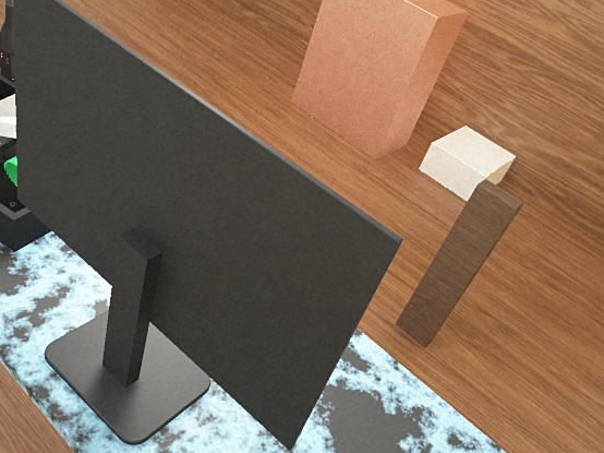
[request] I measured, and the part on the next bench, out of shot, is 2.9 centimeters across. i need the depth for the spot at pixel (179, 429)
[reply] Relative to the camera, the spot at pixel (179, 429) sits at a depth of 85.6 centimeters.
